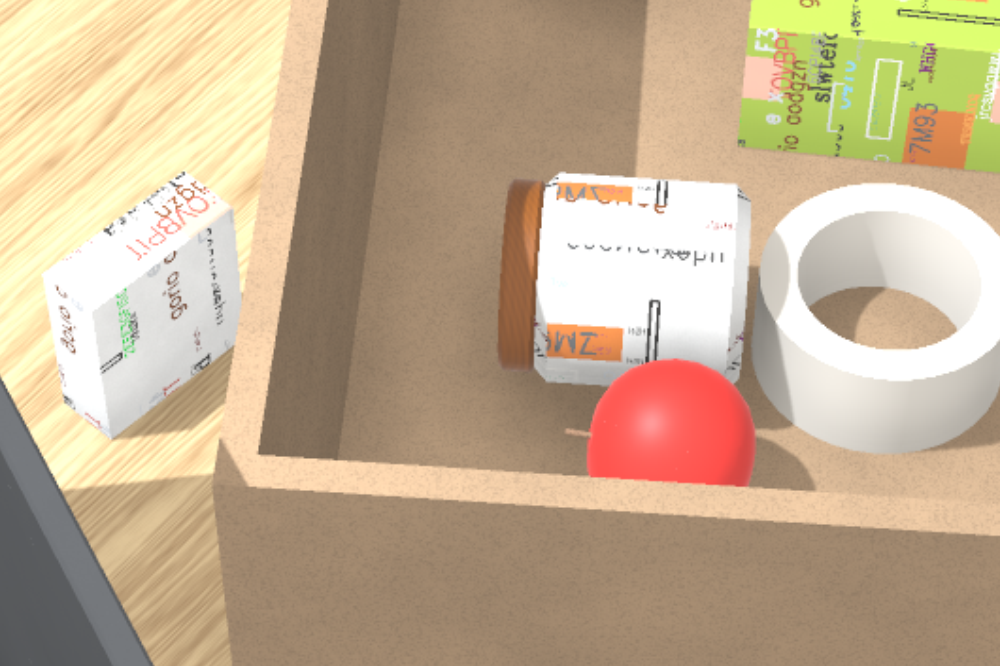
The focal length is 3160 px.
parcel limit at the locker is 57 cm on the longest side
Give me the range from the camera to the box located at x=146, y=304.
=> About 126 cm
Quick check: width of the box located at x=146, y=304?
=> About 9 cm
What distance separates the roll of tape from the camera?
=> About 134 cm
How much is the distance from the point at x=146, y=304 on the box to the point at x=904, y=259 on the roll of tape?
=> About 32 cm
